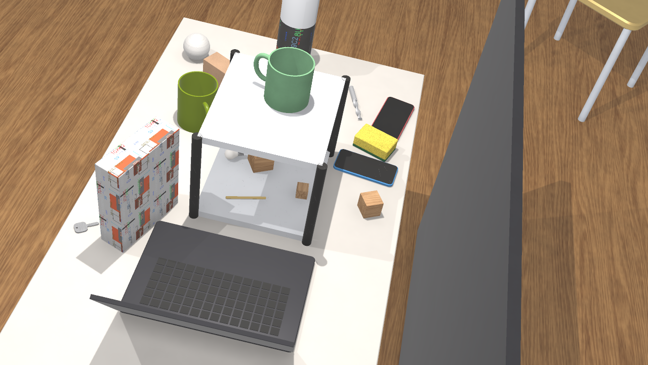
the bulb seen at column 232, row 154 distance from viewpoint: 1.71 metres
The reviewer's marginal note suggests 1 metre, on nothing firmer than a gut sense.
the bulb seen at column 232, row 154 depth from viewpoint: 1.71 metres
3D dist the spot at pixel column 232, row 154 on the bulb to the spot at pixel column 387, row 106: 0.45 metres
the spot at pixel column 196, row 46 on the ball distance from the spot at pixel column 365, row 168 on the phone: 0.53 metres
